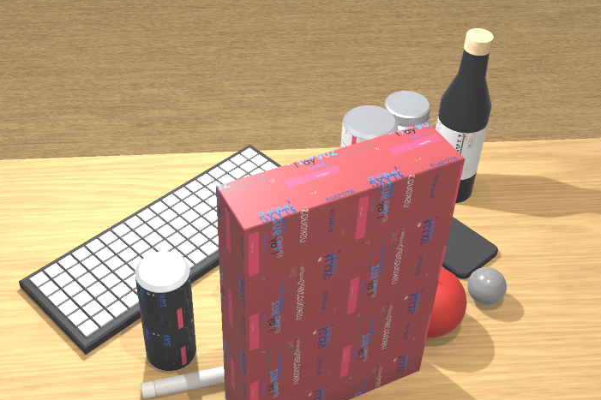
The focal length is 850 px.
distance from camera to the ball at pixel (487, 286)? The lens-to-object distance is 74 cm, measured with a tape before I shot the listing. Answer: 74 cm
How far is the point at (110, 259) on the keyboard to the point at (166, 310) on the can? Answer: approximately 15.2 cm
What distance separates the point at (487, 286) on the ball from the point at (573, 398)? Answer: approximately 11.3 cm
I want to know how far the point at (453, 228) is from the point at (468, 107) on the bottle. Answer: approximately 12 cm
